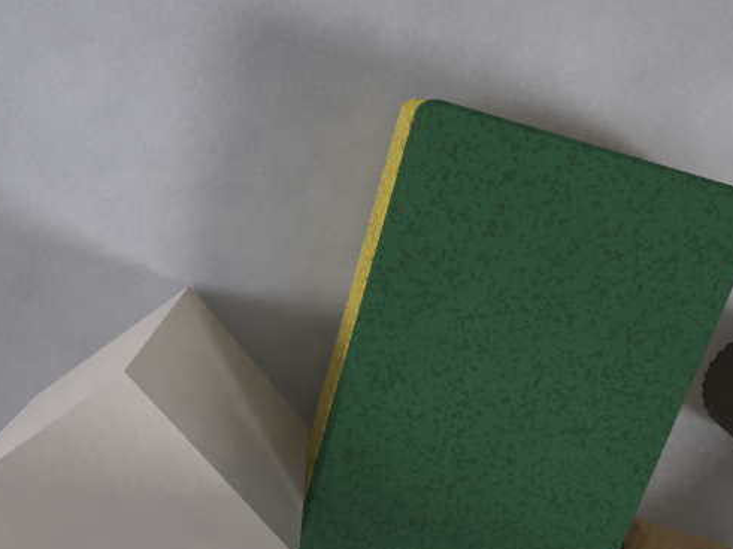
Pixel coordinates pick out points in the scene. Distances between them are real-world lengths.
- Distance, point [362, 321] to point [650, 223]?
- ~59 millimetres
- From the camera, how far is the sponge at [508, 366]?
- ~124 millimetres
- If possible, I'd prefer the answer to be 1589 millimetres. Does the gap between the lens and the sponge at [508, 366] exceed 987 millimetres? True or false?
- false
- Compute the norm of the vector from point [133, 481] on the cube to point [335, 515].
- ~43 millimetres
